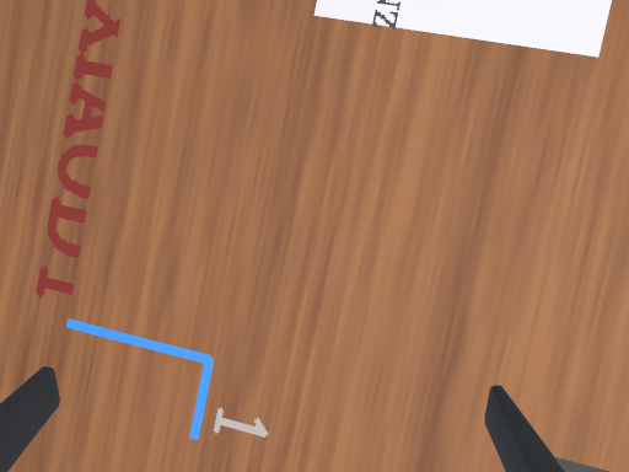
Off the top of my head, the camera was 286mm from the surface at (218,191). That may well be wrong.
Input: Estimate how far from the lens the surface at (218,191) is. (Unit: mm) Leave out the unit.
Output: 133
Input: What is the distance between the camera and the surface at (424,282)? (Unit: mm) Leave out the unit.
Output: 126
